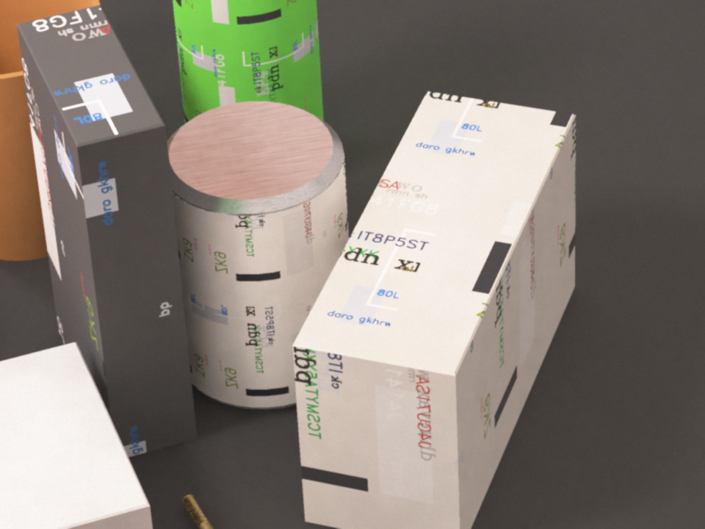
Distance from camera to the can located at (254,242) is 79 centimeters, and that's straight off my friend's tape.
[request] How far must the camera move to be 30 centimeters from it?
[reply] 49 centimeters
